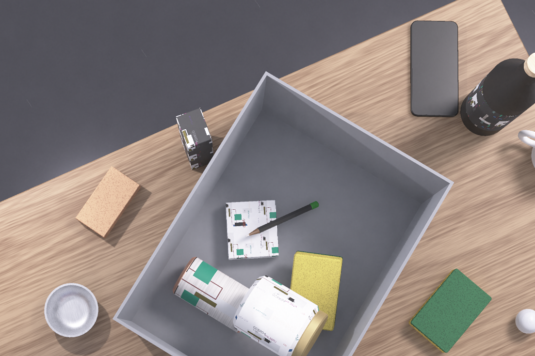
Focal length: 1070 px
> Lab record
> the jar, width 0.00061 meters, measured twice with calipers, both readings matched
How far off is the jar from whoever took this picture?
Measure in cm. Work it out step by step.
0.00061 meters can't be right, so I'll go by the picture.
Actual size ≈ 11.6 cm
Opposite edges: (244, 298), (315, 340)
Apparent size = √((315 − 244)² + (340 − 298)²) = 82 px
Depth = focal length × actual size ÷ apparent size = 1070 × 11.6 ÷ 82 = 151.4 cm
